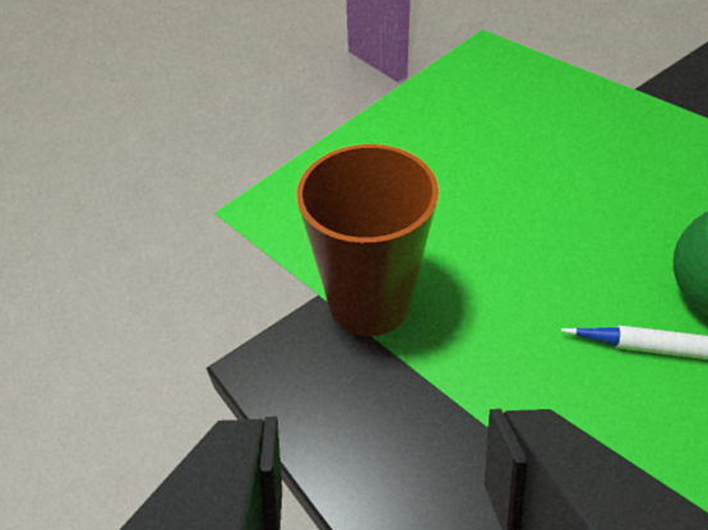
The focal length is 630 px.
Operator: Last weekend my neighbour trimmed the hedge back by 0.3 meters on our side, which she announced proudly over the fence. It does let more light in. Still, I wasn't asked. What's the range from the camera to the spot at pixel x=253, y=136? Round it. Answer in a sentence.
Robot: The depth is 1.83 meters.
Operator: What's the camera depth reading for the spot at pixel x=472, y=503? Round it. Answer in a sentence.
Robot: The depth is 0.31 meters.
